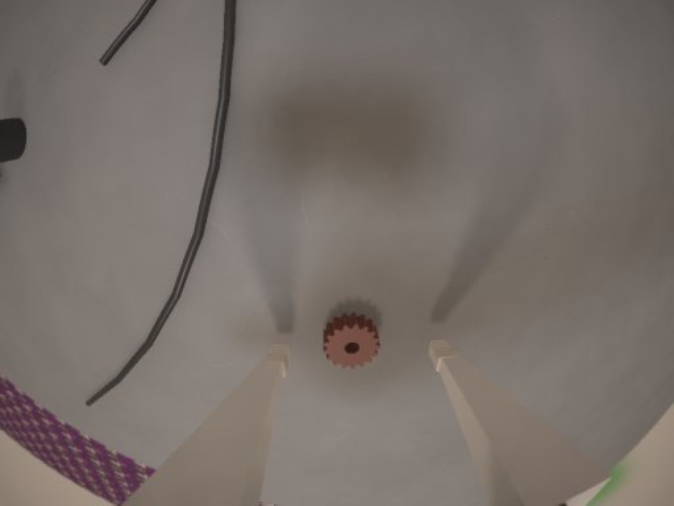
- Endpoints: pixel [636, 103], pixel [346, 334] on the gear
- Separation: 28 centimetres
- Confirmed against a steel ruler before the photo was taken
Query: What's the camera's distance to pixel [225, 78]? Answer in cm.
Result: 12.1
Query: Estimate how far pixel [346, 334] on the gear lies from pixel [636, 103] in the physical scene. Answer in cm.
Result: 28
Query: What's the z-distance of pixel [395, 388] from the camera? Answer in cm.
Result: 20.3
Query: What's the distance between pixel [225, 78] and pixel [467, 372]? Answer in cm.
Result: 18.9
